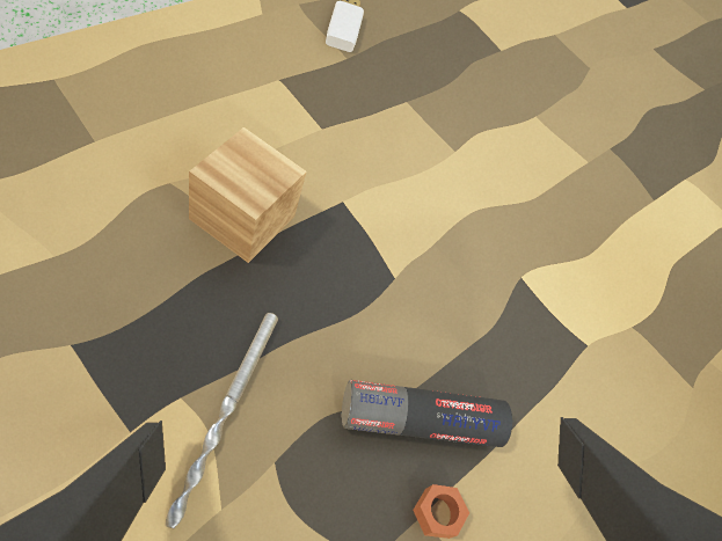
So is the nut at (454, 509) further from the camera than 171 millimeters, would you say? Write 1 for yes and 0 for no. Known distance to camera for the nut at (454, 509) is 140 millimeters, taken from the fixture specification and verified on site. 0
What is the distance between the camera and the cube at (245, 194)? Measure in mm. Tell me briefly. It's 148 millimeters away.
